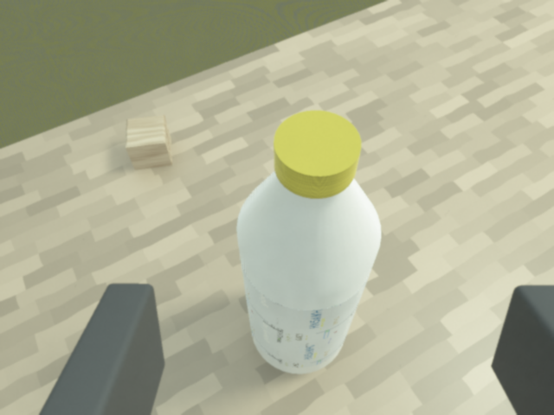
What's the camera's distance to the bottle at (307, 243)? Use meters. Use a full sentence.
The scene depth at the bottle at (307, 243) is 0.175 metres.
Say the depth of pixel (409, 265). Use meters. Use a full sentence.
Pixel (409, 265) sits 0.336 metres from the camera.
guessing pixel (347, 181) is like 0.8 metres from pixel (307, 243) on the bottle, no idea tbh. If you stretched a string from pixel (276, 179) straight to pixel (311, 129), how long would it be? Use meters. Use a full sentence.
Between pixel (276, 179) and pixel (311, 129), the distance is 0.025 metres.
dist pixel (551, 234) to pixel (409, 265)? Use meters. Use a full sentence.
A straight line from pixel (551, 234) to pixel (409, 265) would be 0.115 metres long.
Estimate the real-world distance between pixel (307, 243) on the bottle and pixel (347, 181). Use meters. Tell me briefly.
Straight-line distance, pixel (307, 243) on the bottle to pixel (347, 181): 0.03 metres.
